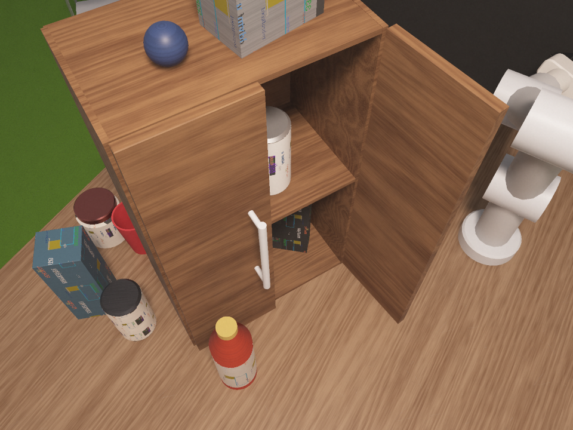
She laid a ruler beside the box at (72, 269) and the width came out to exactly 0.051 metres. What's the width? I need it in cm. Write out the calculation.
Physical span ~ 5.1 cm, as given
Answer: 5.1 cm
